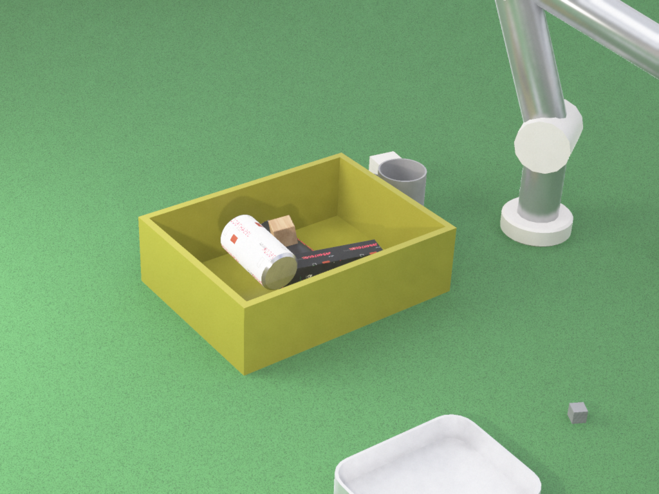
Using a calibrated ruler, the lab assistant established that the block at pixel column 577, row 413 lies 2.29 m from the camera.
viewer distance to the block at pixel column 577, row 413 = 2.29 m
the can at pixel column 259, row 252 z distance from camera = 2.44 m
